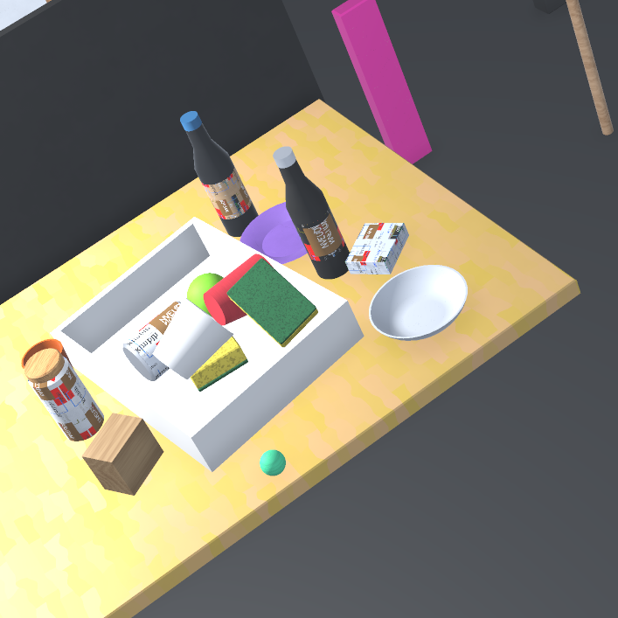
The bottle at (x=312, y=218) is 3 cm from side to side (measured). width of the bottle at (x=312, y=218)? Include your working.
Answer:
Actual size = 3.0 cm (given)
Answer: 3.0 cm
